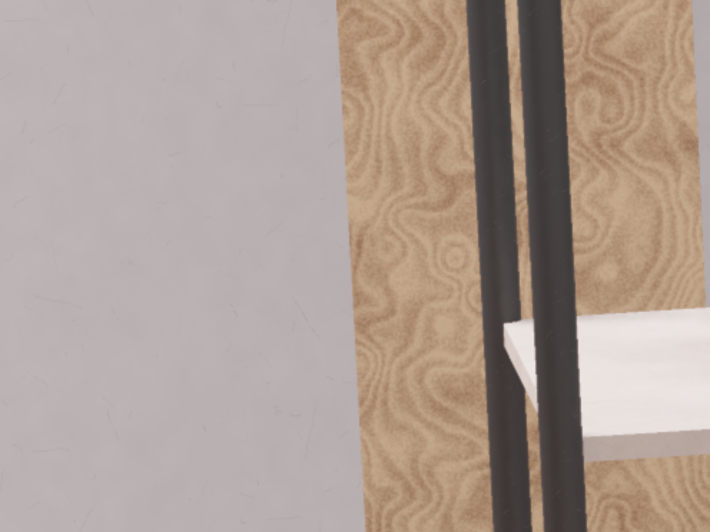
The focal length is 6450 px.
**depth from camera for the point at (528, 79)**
237 centimeters from the camera.

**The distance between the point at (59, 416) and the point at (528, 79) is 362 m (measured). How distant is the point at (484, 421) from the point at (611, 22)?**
Close to 29 centimeters.

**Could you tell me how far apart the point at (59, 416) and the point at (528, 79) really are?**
That 362 m doesn't fit this picture. I'd estimate 362 centimeters.

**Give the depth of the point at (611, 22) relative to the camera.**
440 centimeters or so.

